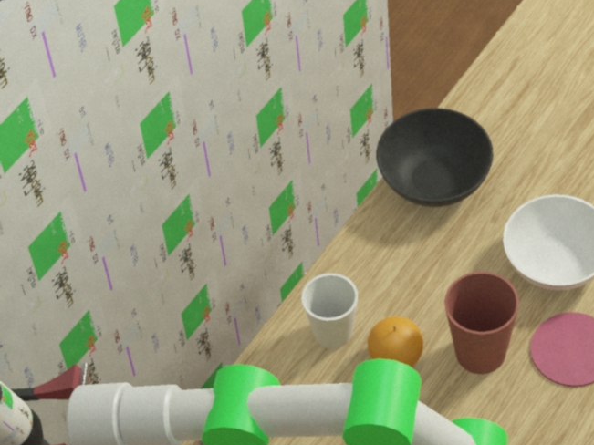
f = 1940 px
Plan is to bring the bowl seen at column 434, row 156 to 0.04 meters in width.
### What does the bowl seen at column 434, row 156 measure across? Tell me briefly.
Maybe 0.15 meters.

